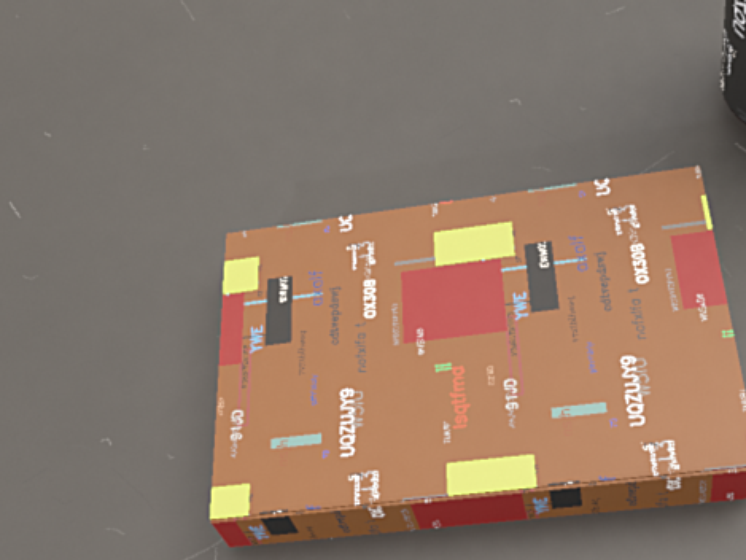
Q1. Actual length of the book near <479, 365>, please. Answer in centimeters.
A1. about 17.8 centimetres

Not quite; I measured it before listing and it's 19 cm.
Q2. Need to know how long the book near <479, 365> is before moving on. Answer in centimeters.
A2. 19 centimetres

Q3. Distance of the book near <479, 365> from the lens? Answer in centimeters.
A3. about 44.7 centimetres

